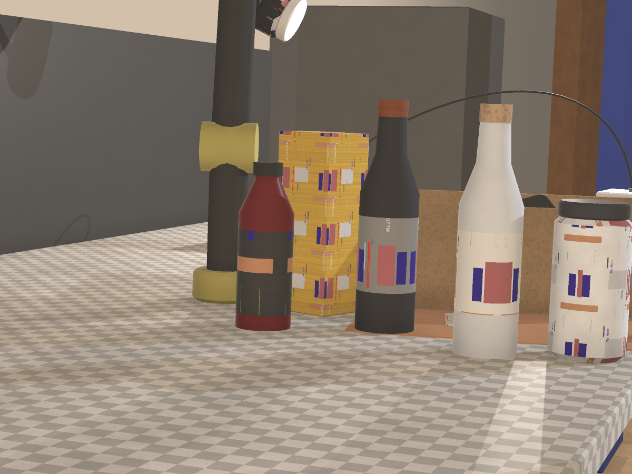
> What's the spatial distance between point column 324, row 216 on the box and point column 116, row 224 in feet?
2.7 feet
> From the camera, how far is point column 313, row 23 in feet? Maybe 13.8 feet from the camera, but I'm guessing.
12.7 feet
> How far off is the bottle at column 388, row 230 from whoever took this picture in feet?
4.3 feet
